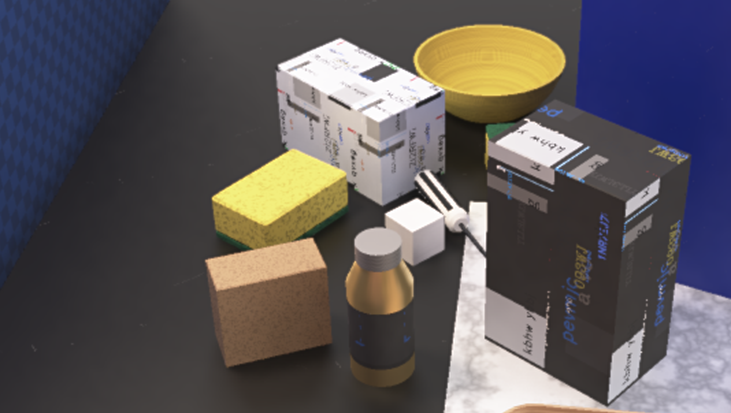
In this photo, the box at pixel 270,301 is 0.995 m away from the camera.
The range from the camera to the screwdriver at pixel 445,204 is 1.153 m.
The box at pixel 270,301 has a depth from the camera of 0.995 m.
